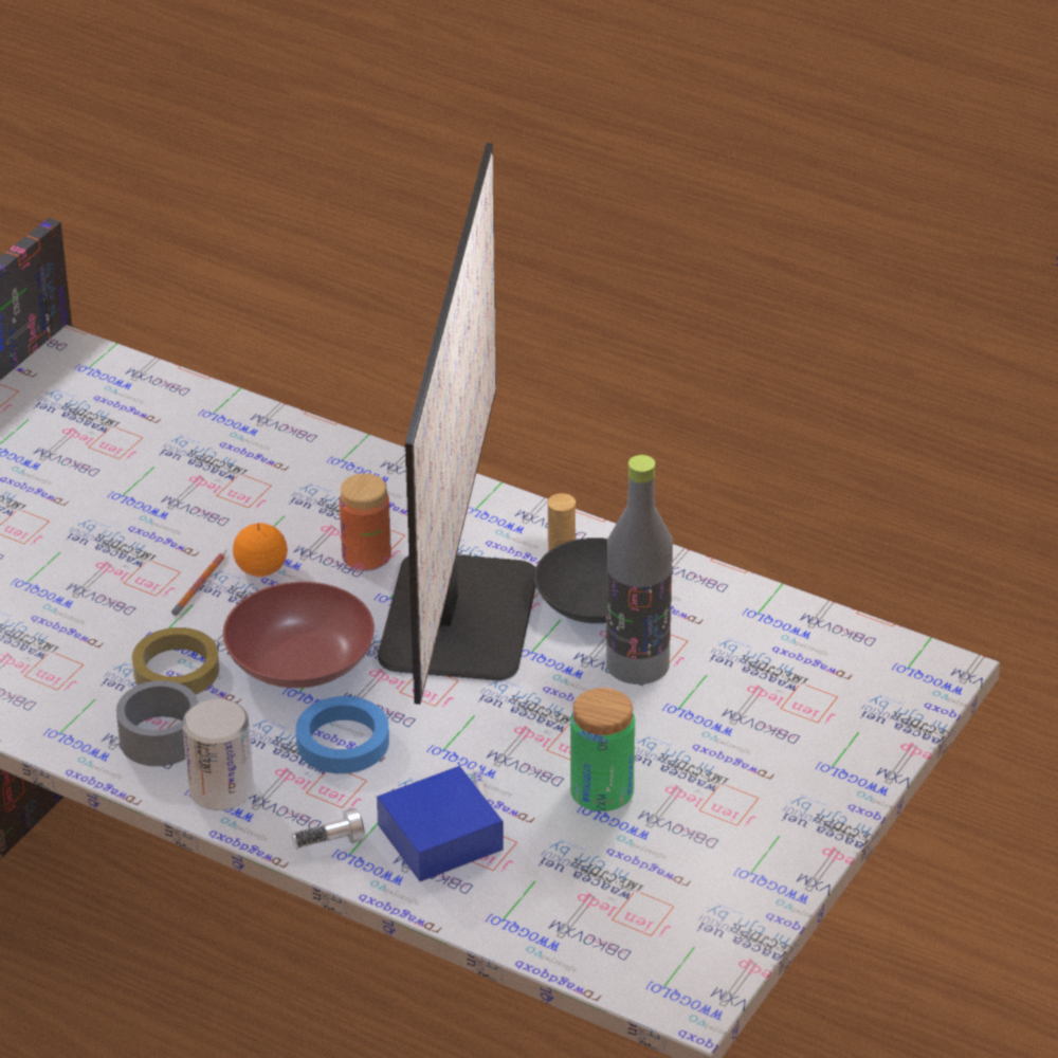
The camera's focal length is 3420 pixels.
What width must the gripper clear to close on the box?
12 cm
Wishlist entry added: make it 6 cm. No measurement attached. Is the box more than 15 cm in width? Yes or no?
No
